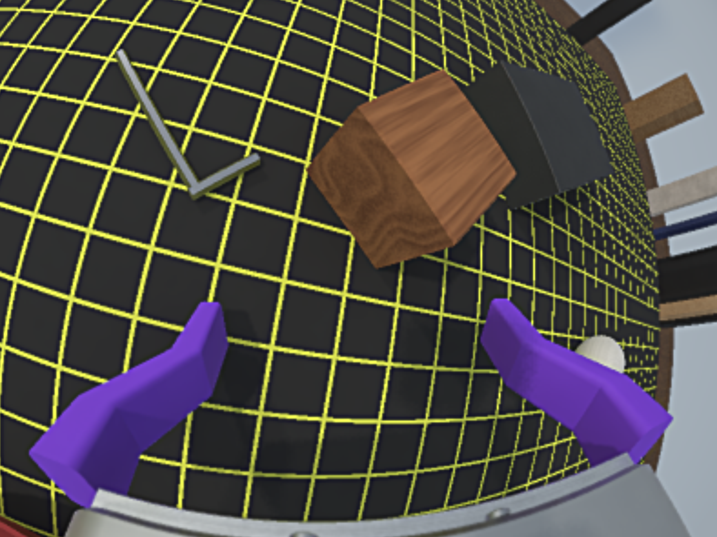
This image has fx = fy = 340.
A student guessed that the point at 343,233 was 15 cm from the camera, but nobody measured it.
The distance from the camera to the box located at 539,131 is 17.2 cm.
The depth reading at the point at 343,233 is 14.8 cm.
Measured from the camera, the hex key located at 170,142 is 11.4 cm away.
